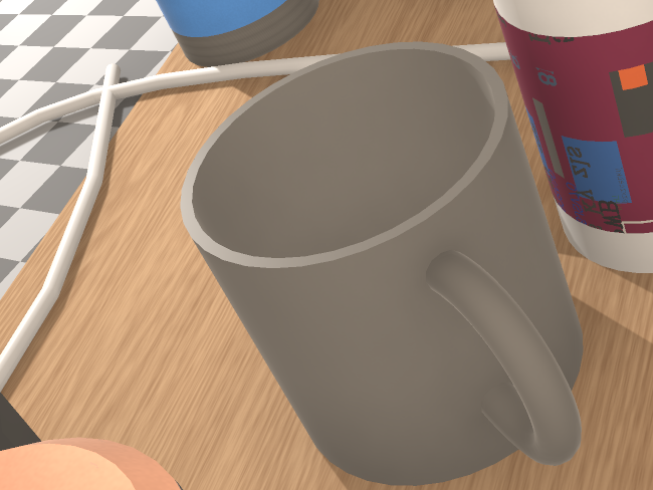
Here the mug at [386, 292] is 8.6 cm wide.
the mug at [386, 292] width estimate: 8.6 cm
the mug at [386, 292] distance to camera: 28.2 cm
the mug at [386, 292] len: 12.5 cm
